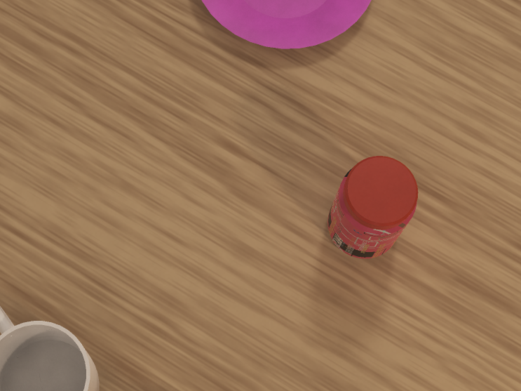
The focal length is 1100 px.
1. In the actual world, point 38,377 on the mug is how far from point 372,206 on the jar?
approximately 313 mm
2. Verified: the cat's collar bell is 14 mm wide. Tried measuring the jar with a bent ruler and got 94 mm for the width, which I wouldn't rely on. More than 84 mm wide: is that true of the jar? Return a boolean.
false
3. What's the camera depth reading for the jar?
approximately 857 mm
